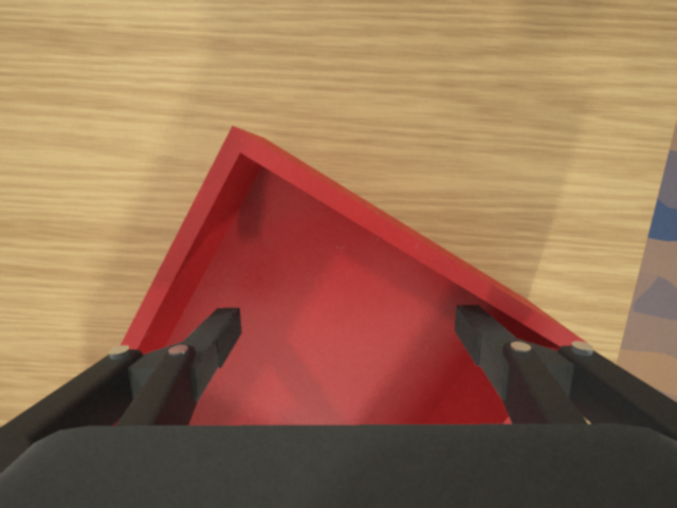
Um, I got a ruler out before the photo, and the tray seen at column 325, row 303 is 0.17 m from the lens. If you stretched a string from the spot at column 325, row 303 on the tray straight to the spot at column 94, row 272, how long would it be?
Approx. 0.107 m
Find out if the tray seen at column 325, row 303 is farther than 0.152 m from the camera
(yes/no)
Yes
